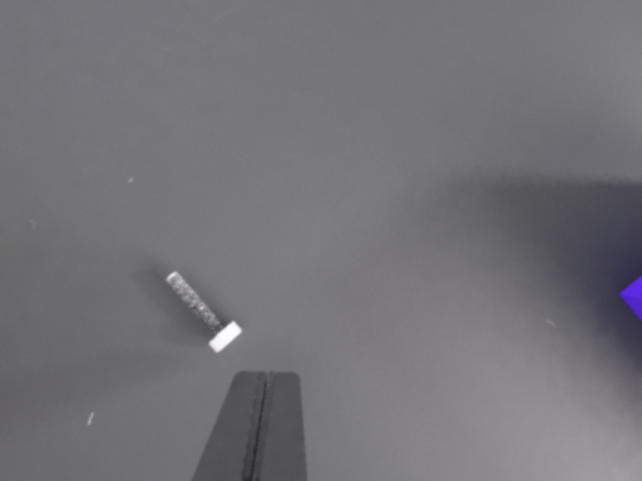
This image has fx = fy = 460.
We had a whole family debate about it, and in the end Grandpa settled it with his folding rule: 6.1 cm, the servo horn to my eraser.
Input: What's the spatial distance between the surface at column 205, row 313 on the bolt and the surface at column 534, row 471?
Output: 11.1 cm
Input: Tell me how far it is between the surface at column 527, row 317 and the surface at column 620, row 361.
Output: 3 cm
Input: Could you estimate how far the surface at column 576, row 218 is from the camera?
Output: 13.8 cm
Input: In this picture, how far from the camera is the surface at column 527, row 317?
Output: 13.9 cm
